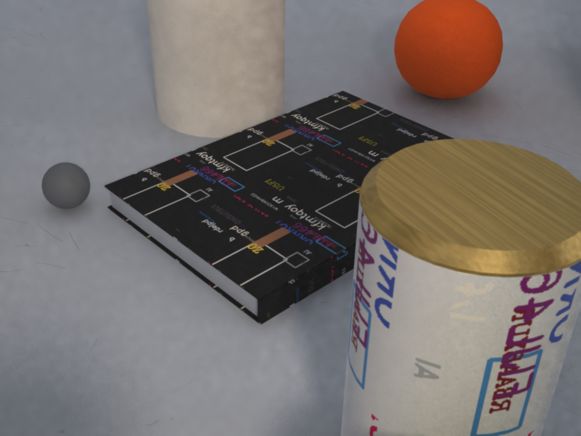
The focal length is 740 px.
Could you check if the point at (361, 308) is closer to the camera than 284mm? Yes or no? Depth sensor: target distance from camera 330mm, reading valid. No.
